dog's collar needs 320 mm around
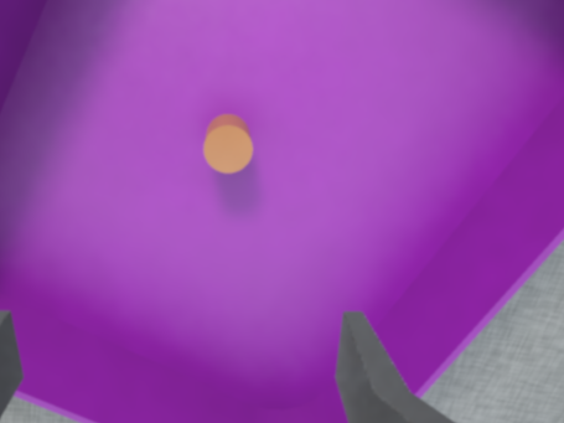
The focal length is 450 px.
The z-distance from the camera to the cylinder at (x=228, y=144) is 198 mm.
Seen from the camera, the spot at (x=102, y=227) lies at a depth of 235 mm.
